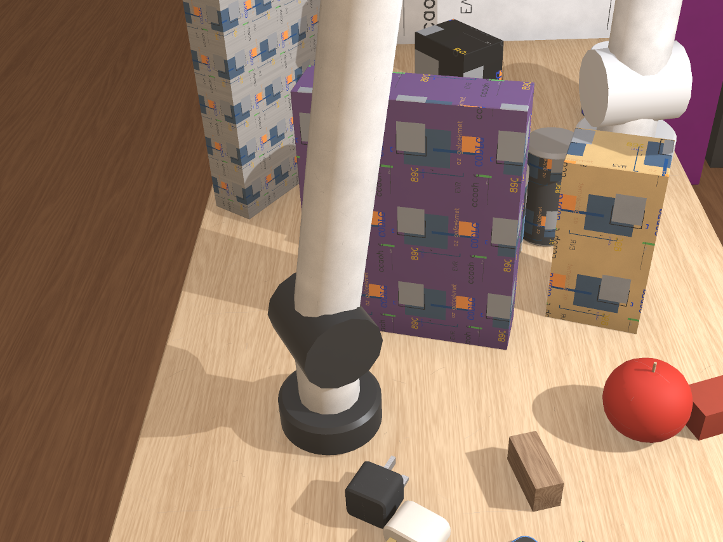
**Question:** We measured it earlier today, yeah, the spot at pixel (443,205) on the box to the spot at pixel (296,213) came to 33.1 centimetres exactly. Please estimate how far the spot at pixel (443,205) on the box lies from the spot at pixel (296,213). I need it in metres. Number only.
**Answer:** 0.331

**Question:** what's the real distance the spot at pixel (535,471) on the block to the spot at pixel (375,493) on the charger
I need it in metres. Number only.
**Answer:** 0.133

